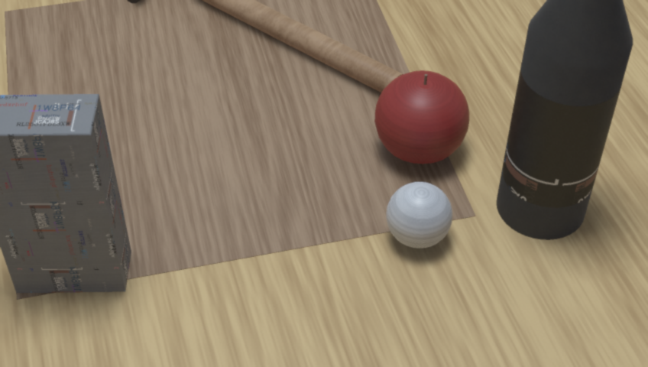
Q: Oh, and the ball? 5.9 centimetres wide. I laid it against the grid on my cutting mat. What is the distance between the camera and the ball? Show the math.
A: Actual size ≈ 5.9 cm (as stated)
Edges: (396, 238), (442, 192)
Apparent size = √((442 - 396)² + (238 - 192)²) = 65 px
Focal length ≈ 1020 px
Distance from the camera = focal length · actual size / apparent size = 1020 · 5.9 / 65 = 92.6 cm
